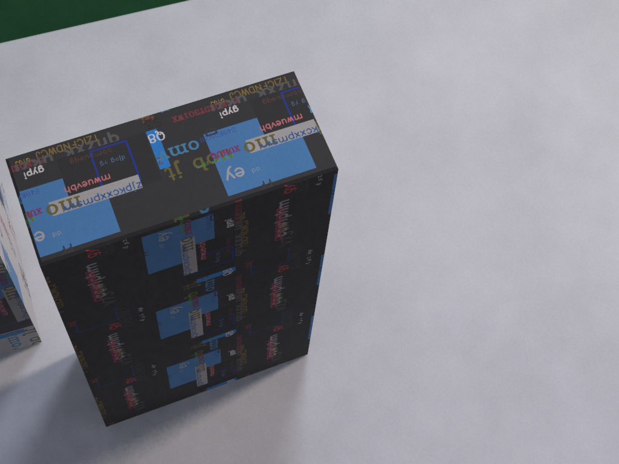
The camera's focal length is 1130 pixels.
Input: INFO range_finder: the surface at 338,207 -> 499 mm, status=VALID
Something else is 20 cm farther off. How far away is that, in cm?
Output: 69.9 cm
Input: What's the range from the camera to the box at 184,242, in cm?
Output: about 32.4 cm
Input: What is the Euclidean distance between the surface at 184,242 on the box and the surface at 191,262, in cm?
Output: about 1.6 cm
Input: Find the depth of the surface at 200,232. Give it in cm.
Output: about 32.2 cm
